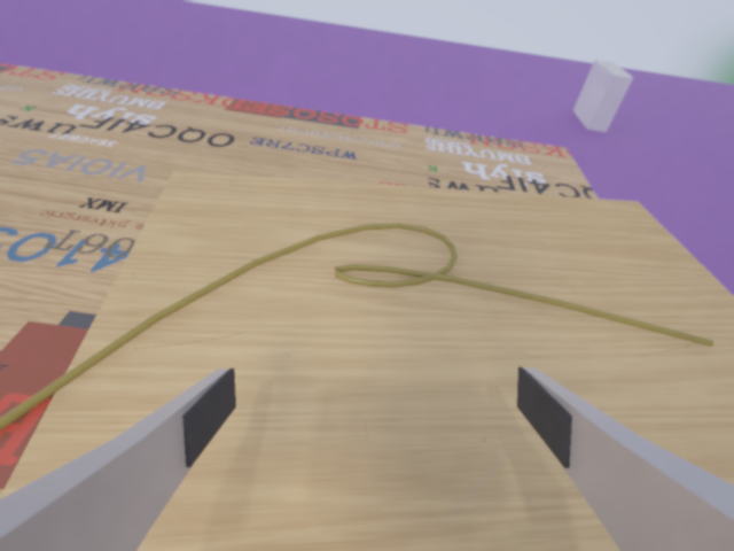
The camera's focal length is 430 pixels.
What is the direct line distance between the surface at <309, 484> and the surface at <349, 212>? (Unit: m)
Straight line: 0.189 m.
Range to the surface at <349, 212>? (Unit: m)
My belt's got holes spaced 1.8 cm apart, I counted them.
About 0.305 m from the camera.
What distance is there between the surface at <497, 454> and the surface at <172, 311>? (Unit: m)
roughly 0.166 m
